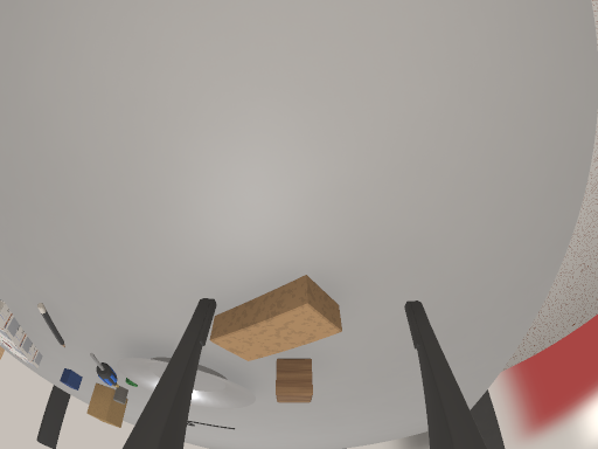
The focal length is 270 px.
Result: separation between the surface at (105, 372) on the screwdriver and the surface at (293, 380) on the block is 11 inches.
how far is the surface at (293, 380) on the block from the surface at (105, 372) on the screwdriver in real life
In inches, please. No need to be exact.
11 inches

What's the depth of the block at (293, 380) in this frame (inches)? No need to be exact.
8 inches

